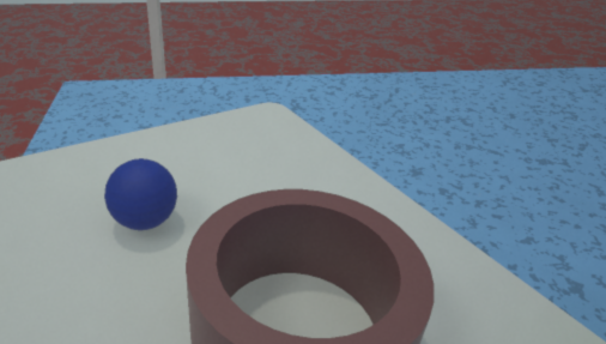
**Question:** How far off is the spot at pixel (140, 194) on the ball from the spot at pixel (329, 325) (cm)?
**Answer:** 12 centimetres

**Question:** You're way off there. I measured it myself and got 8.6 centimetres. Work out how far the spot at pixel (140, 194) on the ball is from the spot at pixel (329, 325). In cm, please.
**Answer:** 8.6 centimetres

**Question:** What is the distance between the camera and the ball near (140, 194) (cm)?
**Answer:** 17.2 centimetres

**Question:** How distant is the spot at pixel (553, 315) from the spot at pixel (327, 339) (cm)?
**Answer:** 10.4 centimetres

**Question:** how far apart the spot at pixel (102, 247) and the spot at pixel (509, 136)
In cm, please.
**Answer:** 24.4 centimetres

